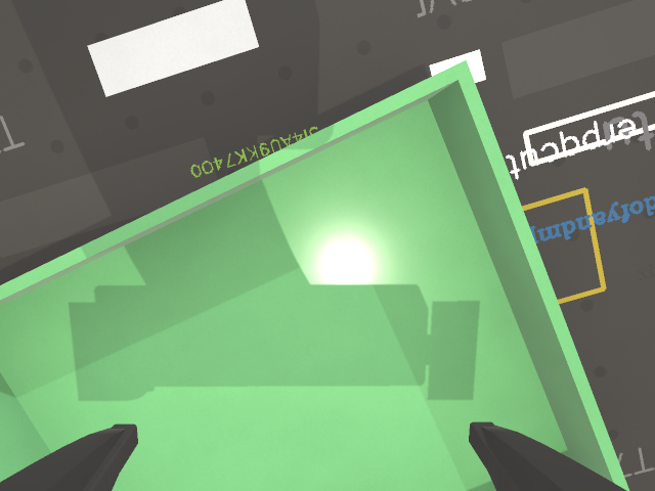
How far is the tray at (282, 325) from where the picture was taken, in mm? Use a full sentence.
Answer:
Measured from the camera, the tray at (282, 325) is 138mm away.
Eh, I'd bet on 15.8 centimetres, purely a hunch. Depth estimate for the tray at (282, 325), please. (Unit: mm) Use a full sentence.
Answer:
Seen from the camera, the tray at (282, 325) lies at a depth of 138mm.
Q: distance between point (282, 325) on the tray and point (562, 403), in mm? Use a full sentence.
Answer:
A string stretched from point (282, 325) on the tray to point (562, 403) would measure 98mm.
